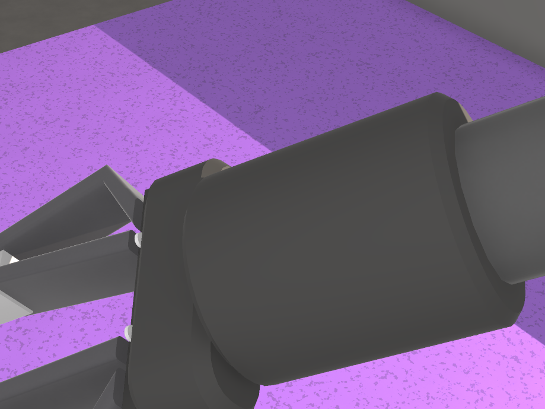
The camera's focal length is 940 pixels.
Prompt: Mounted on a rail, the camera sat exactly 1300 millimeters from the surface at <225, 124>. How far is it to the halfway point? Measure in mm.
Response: 650 millimeters

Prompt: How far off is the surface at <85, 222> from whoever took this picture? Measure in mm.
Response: approximately 413 millimeters

